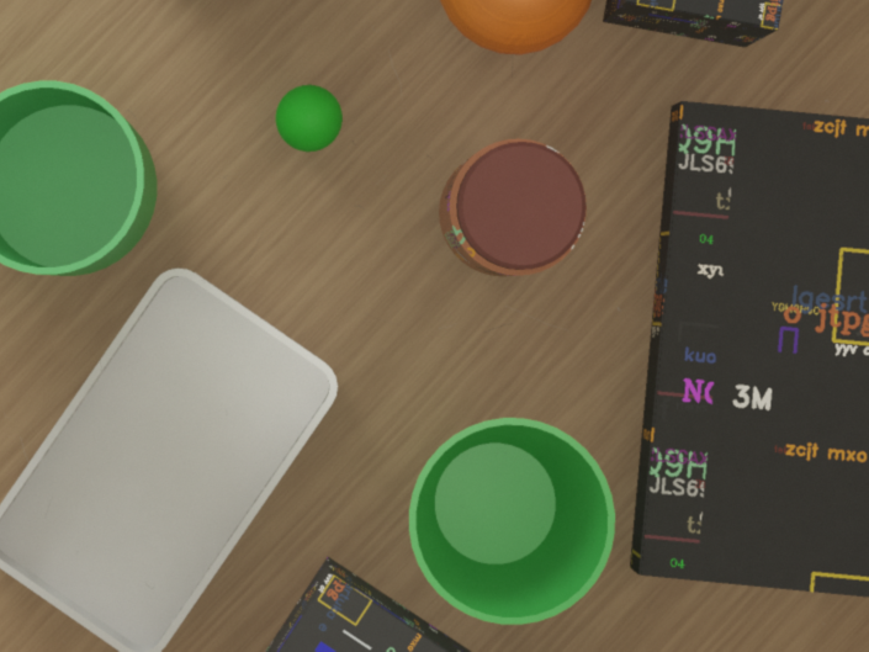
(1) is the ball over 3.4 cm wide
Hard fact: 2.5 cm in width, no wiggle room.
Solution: no
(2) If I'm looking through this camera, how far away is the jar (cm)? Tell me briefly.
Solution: The jar has a depth from the camera of 85 cm.
